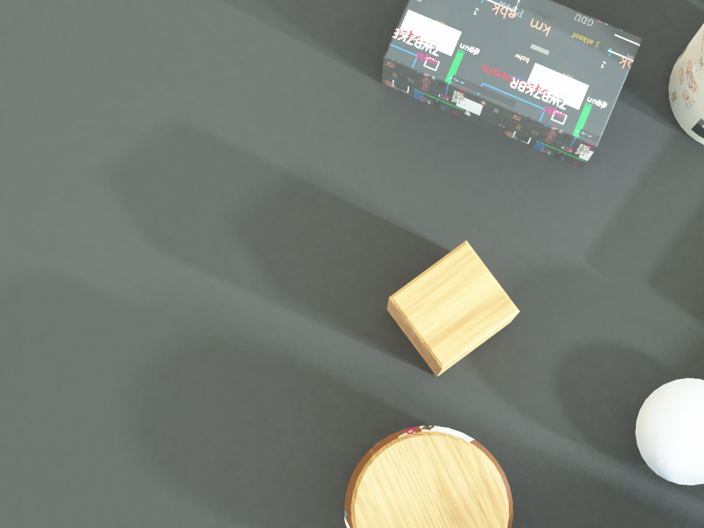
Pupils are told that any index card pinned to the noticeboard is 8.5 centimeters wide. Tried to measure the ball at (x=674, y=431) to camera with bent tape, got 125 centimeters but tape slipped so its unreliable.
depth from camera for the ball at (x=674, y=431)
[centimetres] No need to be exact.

112 centimeters.

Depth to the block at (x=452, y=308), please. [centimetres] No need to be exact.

111 centimeters.

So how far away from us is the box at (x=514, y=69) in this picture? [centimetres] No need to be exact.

112 centimeters.

